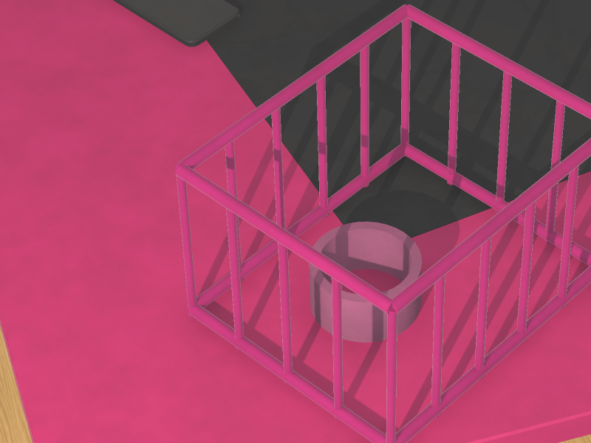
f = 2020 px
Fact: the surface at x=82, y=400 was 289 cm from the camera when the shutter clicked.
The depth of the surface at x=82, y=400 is 289 cm.
